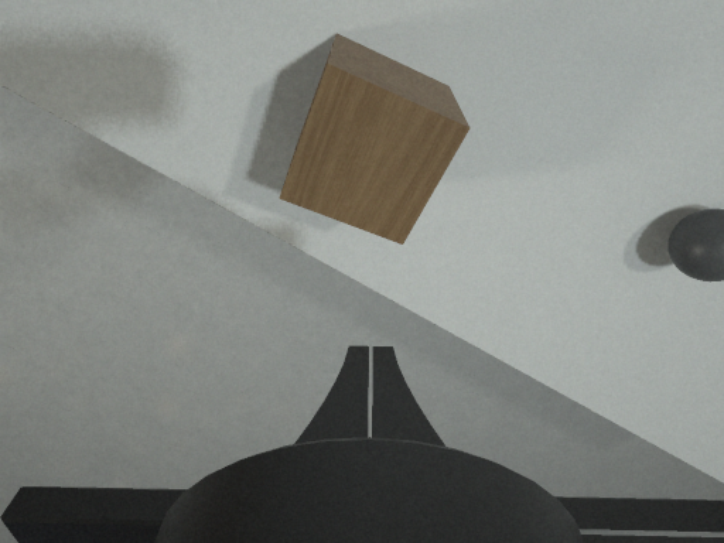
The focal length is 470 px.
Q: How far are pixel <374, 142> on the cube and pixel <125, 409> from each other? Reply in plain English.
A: 181.2 centimetres or so.
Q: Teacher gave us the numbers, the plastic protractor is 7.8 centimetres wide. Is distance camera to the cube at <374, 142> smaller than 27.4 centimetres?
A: Yes
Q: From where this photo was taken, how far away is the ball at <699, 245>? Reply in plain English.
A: It's 24.9 centimetres away.
